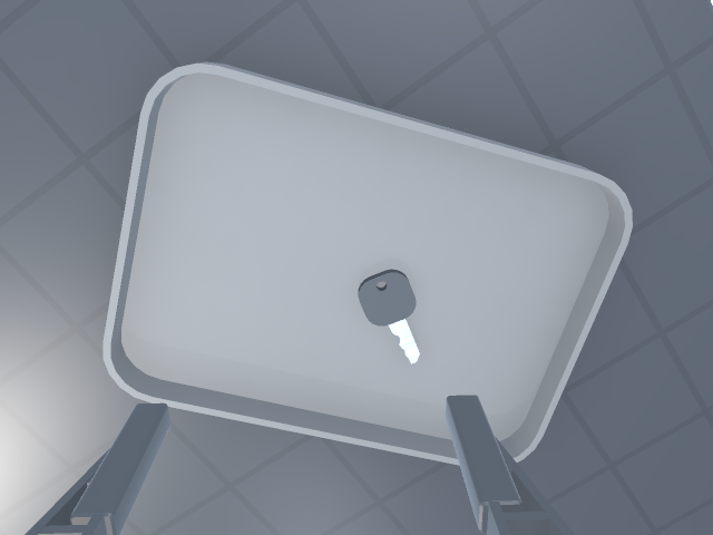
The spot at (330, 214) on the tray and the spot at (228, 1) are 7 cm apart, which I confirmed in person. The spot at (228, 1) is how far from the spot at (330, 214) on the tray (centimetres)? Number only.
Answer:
7
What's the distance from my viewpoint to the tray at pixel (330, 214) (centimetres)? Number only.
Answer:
20
